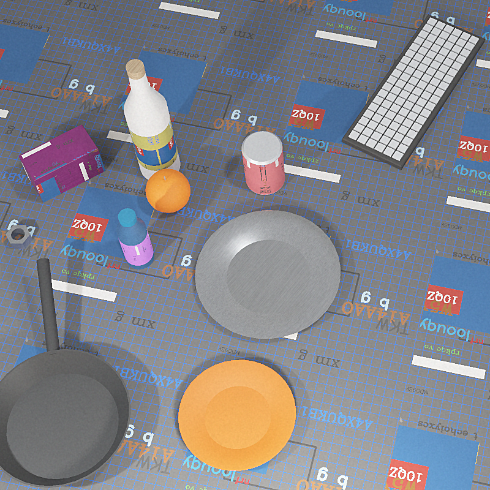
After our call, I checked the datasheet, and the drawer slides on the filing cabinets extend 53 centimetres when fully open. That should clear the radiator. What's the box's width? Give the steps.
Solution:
Distance ≈ 204.7 cm
Endpoints: (29, 180), (96, 146)
Span in pixels = √((96 - 29)² + (180 - 146)²) = 75 px
Focal length ≈ 1120 px
Real span = distance · span in pixels / focal length = 204.7 · 75 / 1120 = 13.7 cm
